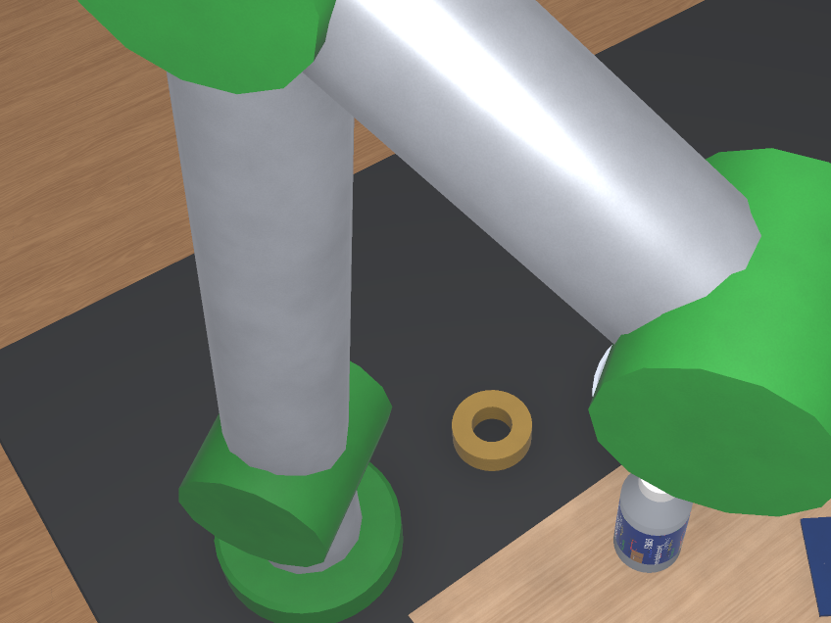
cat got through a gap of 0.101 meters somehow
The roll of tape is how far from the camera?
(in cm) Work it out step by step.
True span: about 6.2 cm
Endpoints: (452, 430), (531, 430)
Apparent span = 531 - 452 = 79 px
Focal length: about 1370 px
Distance from the camera = focal length * true span / apparent span = 1370 * 6.2 / 79 = 107.5 cm
